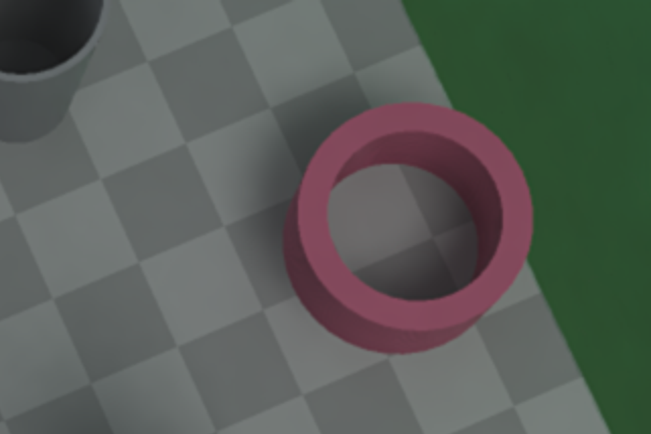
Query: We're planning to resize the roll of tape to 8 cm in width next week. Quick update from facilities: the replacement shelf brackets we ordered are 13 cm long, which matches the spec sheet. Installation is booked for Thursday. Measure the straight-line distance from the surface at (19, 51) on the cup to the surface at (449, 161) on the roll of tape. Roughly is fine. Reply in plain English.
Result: Around 20 cm, point to point.
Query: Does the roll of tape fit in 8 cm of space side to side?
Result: no
